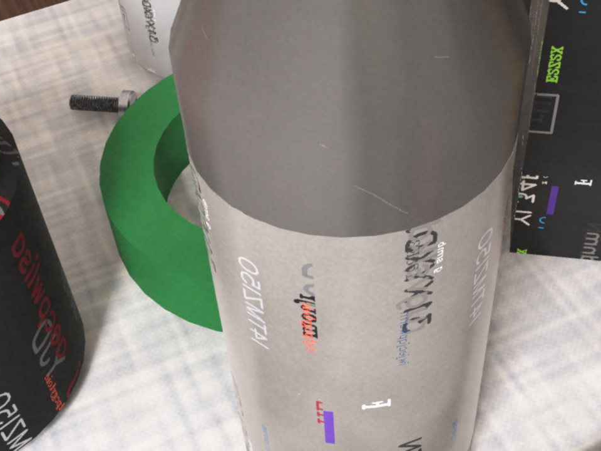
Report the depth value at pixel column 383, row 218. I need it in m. 0.155 meters
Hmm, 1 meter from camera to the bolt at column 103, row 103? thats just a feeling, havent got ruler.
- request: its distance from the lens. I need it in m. 0.354 meters
